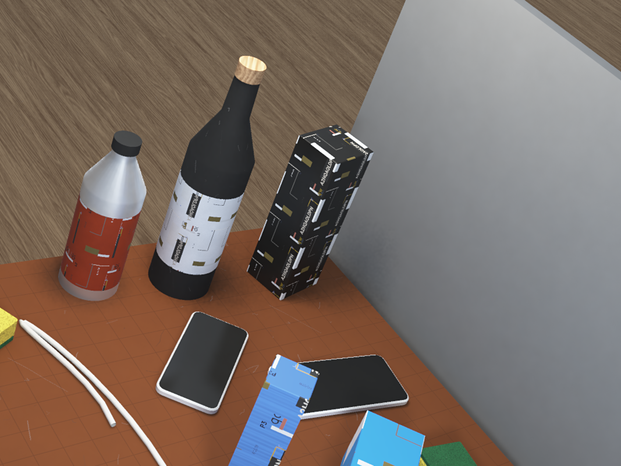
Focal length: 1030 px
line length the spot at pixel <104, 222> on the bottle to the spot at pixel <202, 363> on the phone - 18.7 centimeters
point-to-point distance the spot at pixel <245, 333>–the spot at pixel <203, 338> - 5.6 centimeters
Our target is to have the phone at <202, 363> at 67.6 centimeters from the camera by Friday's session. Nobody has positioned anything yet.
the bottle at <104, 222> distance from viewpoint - 110.3 centimeters
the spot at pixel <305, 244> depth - 123.7 centimeters
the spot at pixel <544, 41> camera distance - 113 centimeters
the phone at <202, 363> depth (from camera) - 113.3 centimeters
